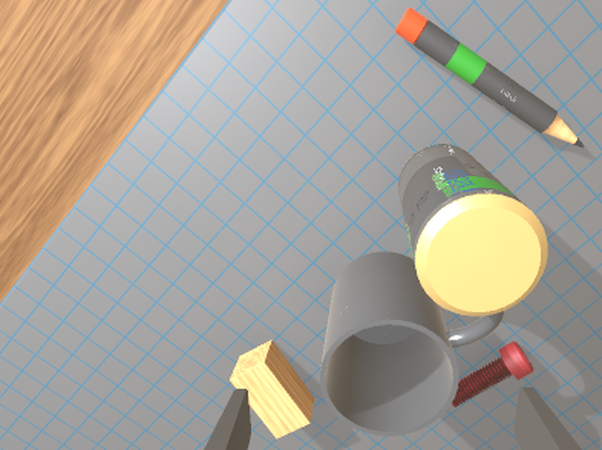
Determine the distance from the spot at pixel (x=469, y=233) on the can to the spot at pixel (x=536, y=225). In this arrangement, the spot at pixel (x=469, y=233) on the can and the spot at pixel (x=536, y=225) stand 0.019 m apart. From what you told me, 0.019 m.
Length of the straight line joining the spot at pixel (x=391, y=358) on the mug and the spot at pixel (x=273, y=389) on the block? I get 0.061 m.
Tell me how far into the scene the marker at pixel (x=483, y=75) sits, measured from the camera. The depth is 0.203 m.
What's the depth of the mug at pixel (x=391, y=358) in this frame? 0.24 m.
